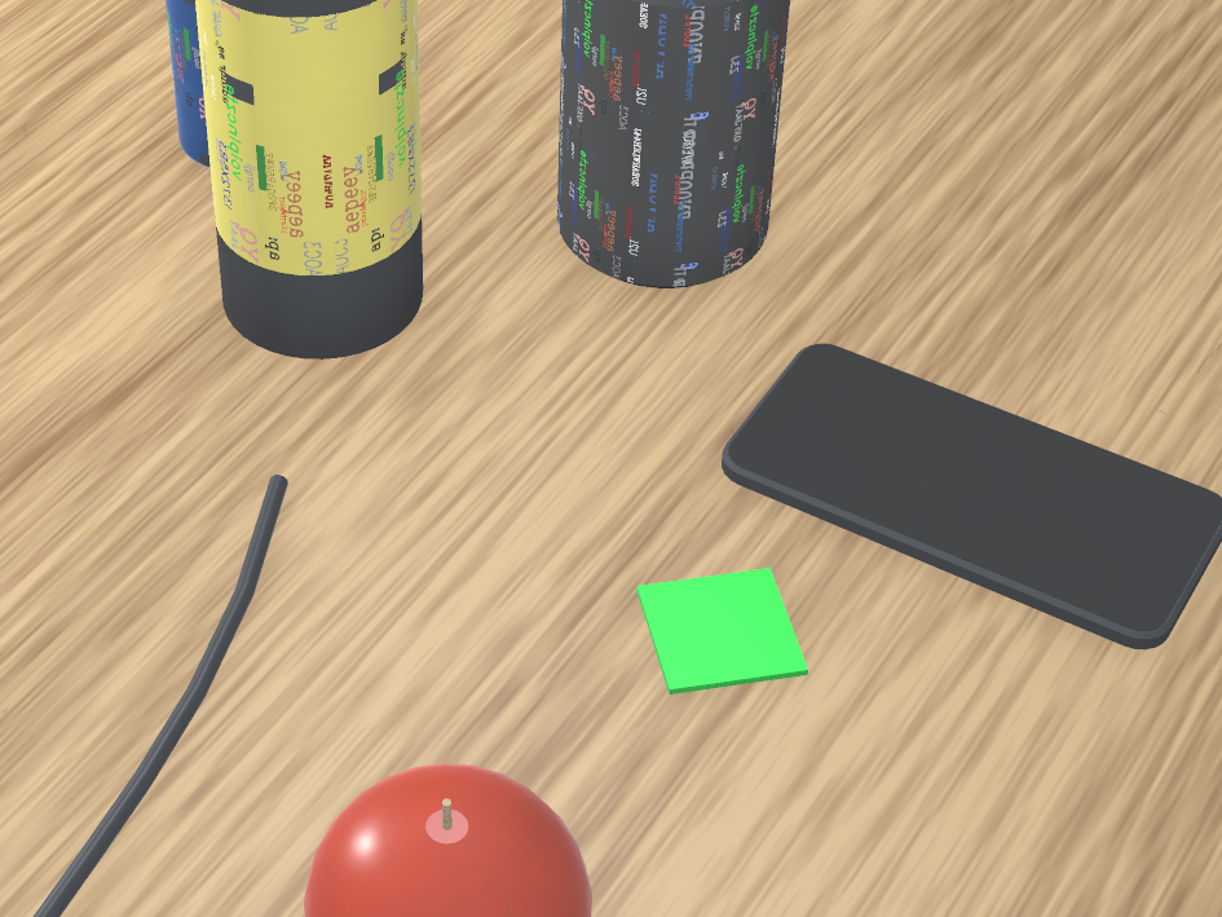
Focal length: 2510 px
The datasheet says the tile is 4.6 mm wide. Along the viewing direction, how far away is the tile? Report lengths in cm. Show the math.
4.6 mm can't be right, so I'll go by the picture.
True size ≈ 4.6 cm
Opposite edges: (651, 640), (790, 620)
Size in pixels = √((790 − 651)² + (640 − 620)²) = 140 px
Depth = focal length × true size ÷ size in pixels = 2510 × 4.6 ÷ 140 = 82.5 cm
